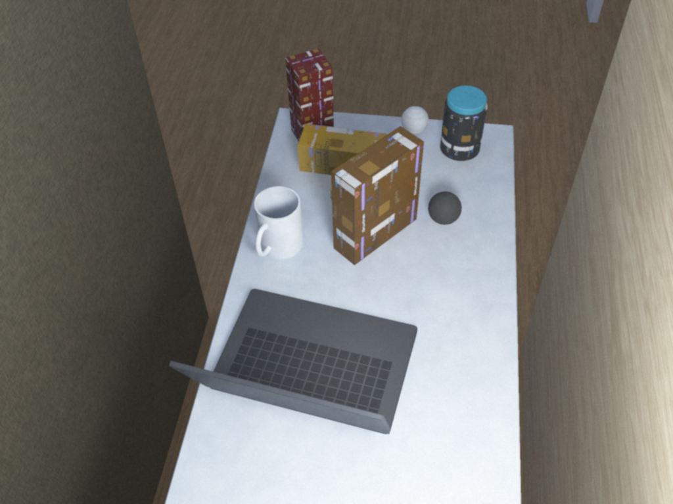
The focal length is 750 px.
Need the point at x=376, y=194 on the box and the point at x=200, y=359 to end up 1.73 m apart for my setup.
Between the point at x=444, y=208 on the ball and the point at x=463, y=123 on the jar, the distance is 0.2 m.
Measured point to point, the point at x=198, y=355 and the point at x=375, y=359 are 1.23 m apart.
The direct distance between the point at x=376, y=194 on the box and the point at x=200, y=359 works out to 1.24 m.
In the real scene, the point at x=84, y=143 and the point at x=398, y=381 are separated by 0.76 m, point to point.
